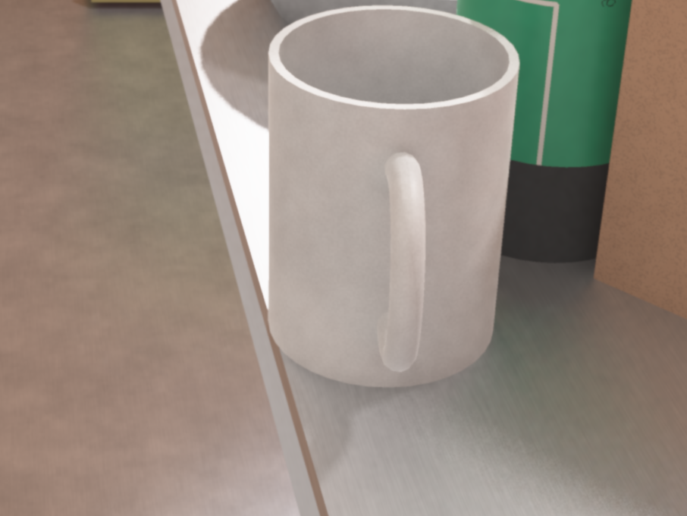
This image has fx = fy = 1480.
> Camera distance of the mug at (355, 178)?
17.2 inches
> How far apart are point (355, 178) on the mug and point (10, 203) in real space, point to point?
60.1 inches
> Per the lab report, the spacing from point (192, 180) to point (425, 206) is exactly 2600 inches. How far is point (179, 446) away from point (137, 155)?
24.8 inches
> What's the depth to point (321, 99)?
16.9 inches
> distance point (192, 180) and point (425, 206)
It looks closer to 60.8 inches, so I'd double-check that 2600 inches.
